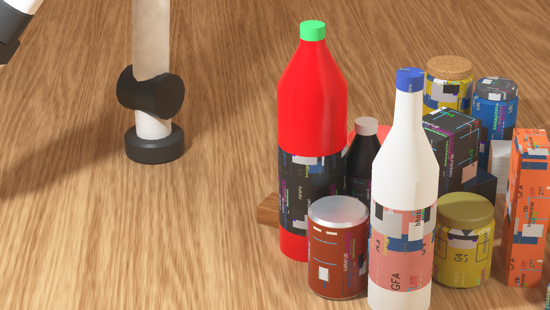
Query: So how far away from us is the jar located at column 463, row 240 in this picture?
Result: about 1171 mm
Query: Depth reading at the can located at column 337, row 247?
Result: about 1153 mm
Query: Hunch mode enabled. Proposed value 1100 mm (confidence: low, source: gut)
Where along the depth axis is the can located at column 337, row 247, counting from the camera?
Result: about 1153 mm
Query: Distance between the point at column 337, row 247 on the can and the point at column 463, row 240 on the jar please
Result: about 154 mm
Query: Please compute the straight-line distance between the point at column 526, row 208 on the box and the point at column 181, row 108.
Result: about 731 mm
